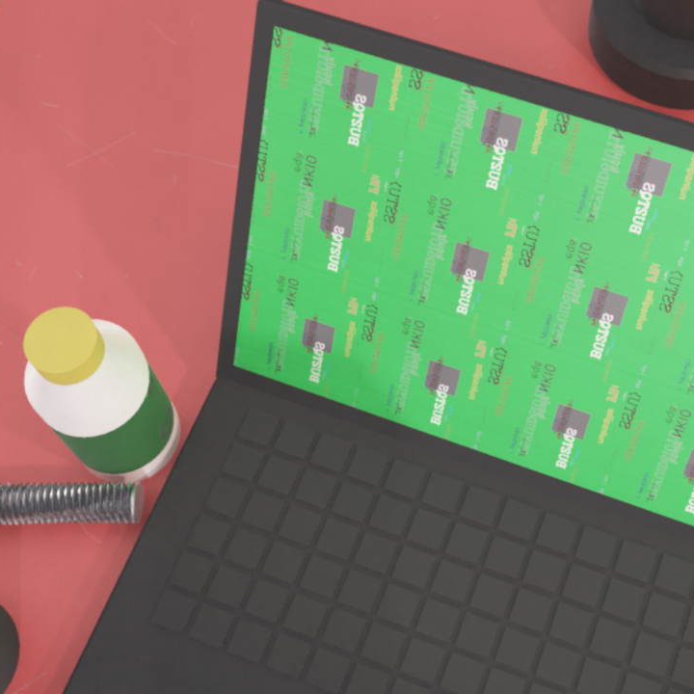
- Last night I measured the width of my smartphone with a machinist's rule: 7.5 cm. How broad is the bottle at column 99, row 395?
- About 5 cm.
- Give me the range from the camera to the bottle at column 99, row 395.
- Estimated at 50.7 cm.
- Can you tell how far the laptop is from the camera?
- Estimated at 54.2 cm.
